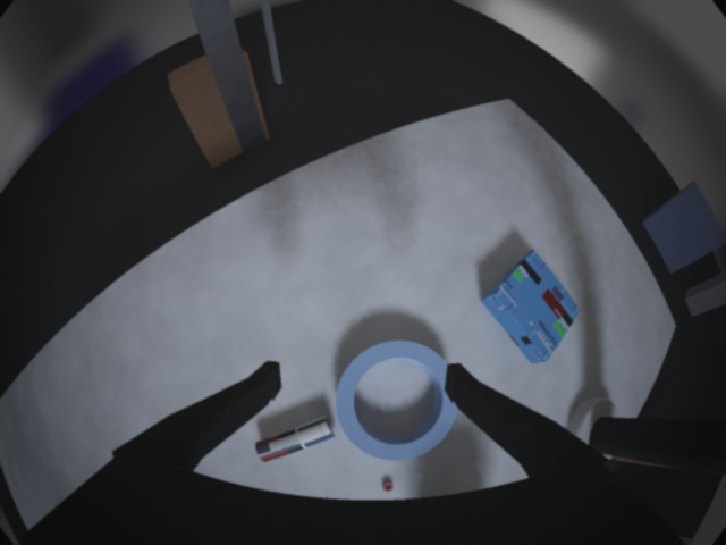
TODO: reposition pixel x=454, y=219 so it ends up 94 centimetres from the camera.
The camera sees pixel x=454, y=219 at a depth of 30 centimetres.
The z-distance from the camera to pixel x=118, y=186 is 128 centimetres.
